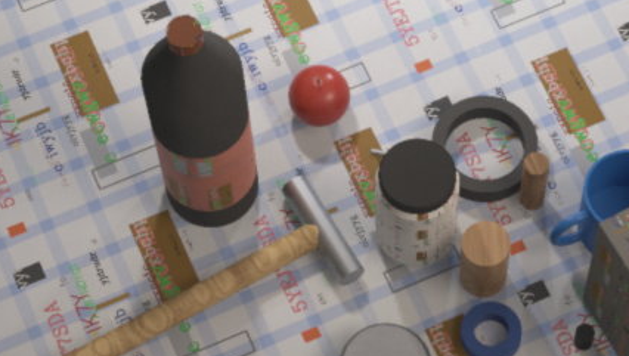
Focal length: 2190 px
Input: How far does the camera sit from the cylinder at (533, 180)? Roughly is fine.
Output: 201 centimeters.
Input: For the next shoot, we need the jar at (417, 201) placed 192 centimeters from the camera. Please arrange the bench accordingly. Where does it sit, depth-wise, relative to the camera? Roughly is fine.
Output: 194 centimeters.
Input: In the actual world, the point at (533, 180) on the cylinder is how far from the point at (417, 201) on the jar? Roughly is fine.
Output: 14 centimeters.
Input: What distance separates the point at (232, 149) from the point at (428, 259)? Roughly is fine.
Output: 22 centimeters.
